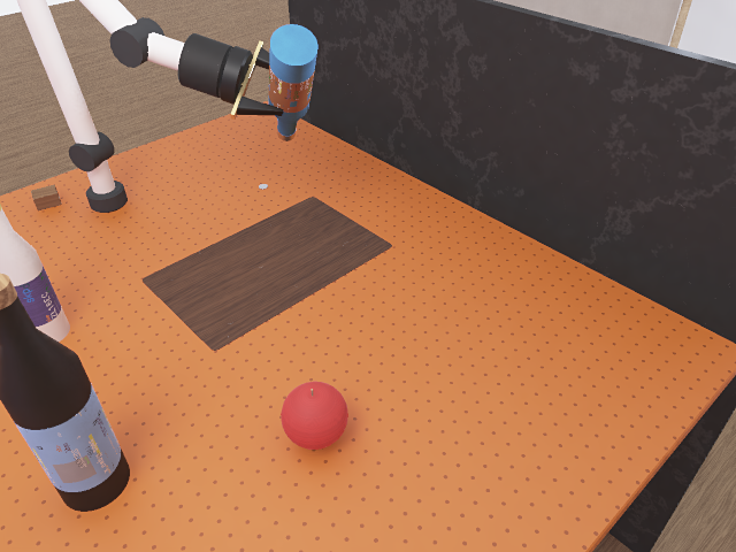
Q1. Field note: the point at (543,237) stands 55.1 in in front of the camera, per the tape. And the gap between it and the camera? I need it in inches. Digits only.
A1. 55.1

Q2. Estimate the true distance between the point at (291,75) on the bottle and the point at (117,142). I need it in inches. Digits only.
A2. 116.3

